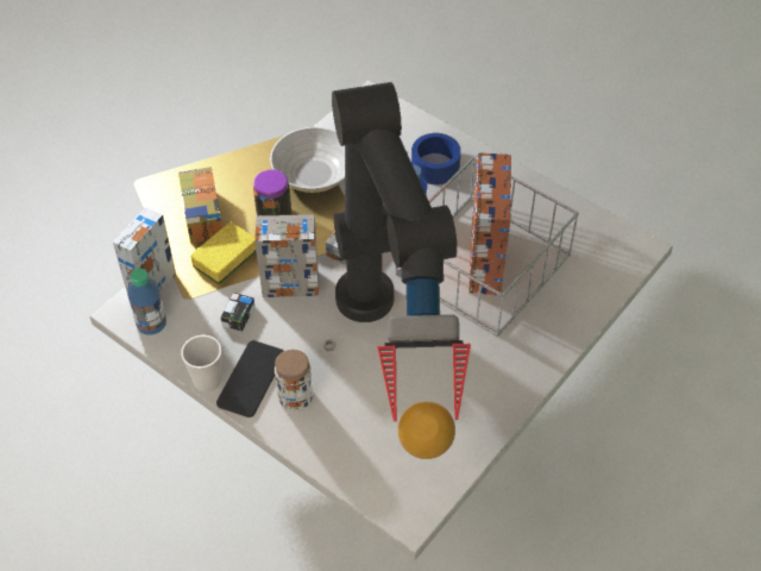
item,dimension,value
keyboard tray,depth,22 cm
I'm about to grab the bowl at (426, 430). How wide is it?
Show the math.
Depth: about 171.6 cm
Edge pixels: (397, 430), (454, 430)
Size in the image = 454 - 397 = 57 px
Focal length: about 1180 px
Actual size = depth * size in the image / focal length = 171.6 * 57 / 1180 = 8.3 cm
